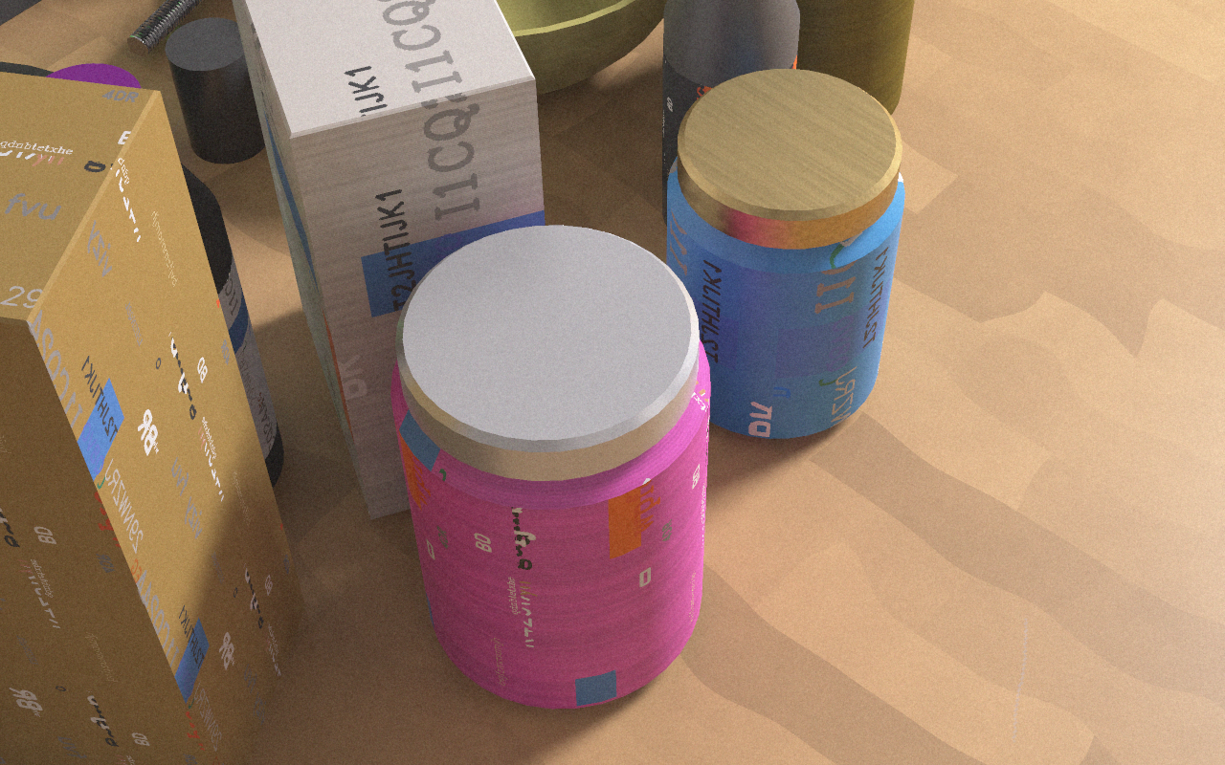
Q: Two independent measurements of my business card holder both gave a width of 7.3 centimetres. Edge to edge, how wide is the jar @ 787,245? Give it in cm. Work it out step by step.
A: Depth ≈ 50.4 cm
Opposite edges: (667, 252), (896, 255)
Size in the image = √((896 − 667)² + (255 − 252)²) = 229 px
Focal length ≈ 1720 px
Actual size = depth × size in the image ÷ focal length = 50.4 × 229 ÷ 1720 = 6.7 cm
